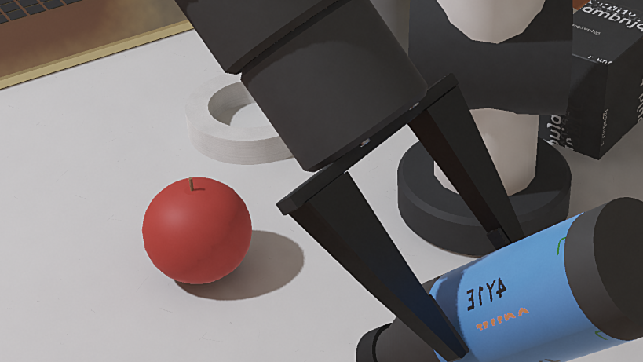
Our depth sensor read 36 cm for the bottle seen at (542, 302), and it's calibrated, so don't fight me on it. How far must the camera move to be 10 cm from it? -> 26 cm
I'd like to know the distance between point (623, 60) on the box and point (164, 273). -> 32 cm
